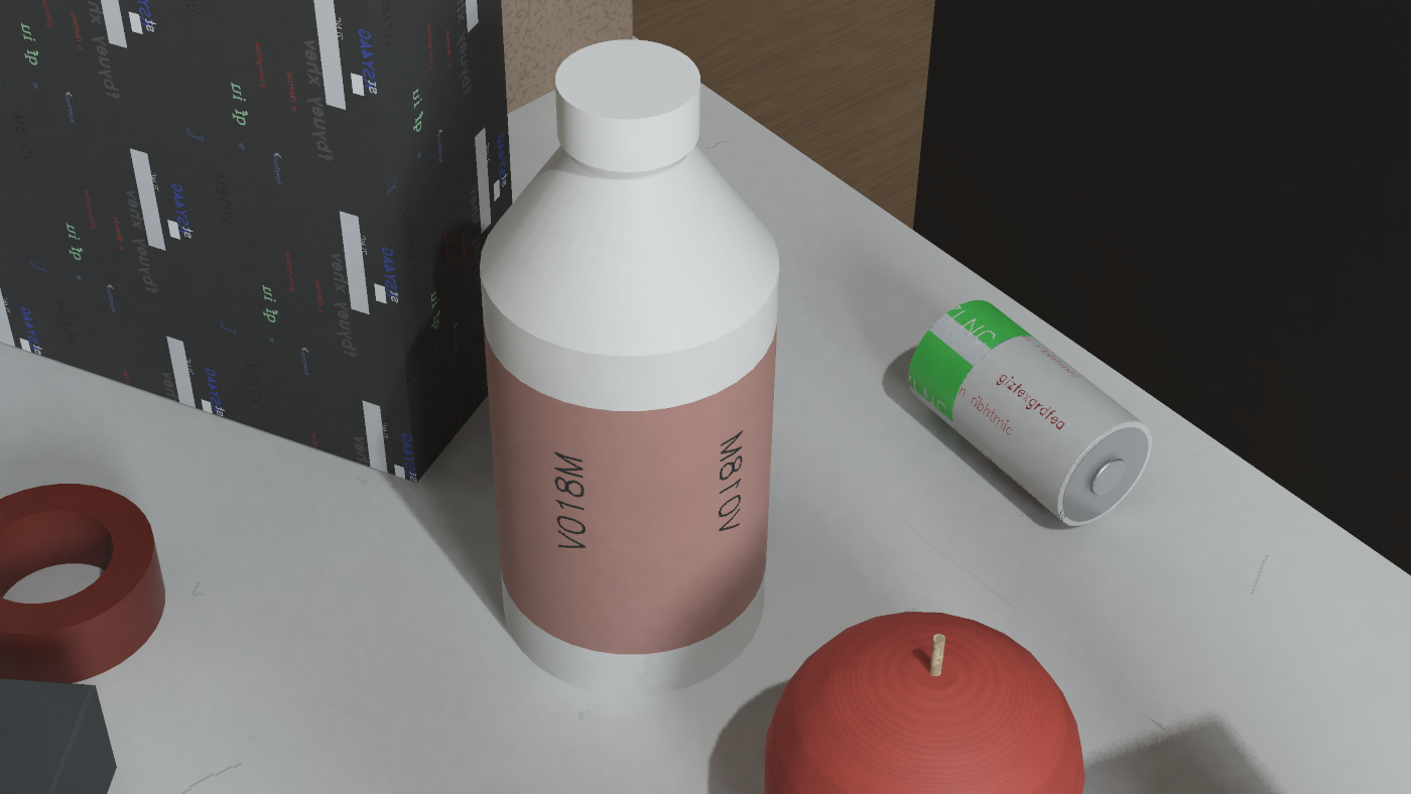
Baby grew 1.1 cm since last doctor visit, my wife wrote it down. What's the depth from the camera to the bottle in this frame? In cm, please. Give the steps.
Real span: about 6.4 cm
Edges: (486, 367), (774, 367)
Apparent span = 774 - 486 = 288 px
Focal length: about 2160 px
Distance = focal length * real span / apparent span = 2160 * 6.4 / 288 = 48.0 cm
